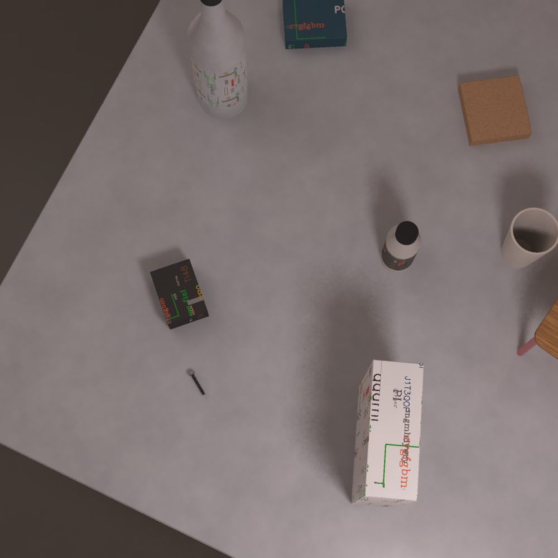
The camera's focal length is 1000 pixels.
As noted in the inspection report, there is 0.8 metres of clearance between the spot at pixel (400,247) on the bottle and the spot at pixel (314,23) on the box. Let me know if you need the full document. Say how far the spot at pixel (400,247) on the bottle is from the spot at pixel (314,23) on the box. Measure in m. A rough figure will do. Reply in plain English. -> According to the information above, 0.8 metres.
